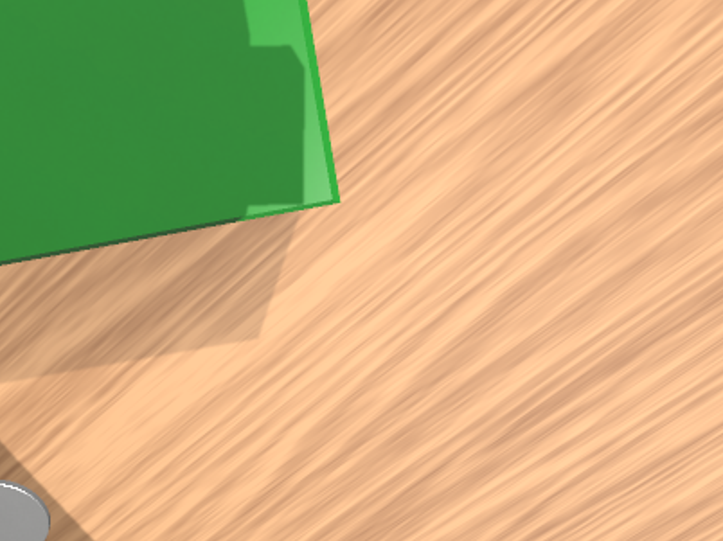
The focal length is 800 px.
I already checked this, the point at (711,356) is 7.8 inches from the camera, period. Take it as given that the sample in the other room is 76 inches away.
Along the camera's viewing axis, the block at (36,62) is 4.5 inches out.
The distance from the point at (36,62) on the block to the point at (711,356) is 6.4 inches.
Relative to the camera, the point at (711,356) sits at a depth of 7.8 inches.
